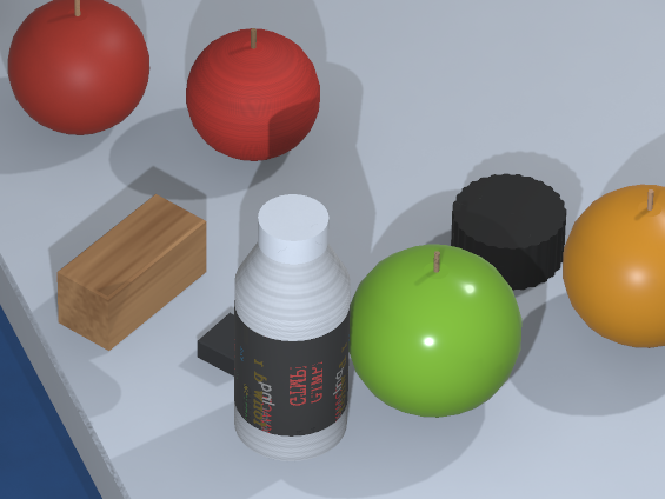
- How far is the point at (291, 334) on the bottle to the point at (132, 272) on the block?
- 0.4 ft.
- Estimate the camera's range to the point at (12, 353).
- 11.4 ft.
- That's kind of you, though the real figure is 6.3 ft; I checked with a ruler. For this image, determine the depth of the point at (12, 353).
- 6.3 ft.
